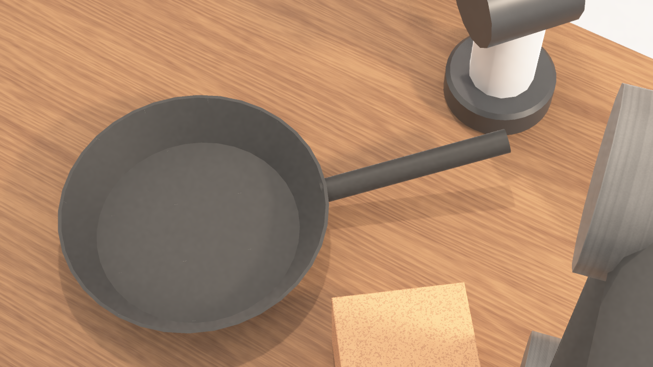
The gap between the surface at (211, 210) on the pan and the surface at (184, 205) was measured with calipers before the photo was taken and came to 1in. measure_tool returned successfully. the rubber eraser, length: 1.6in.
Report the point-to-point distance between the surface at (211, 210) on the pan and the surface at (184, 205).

1in

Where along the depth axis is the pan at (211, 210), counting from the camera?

43.1in from the camera.

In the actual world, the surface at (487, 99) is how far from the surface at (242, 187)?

9.5in

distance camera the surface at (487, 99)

The depth is 43.9in.

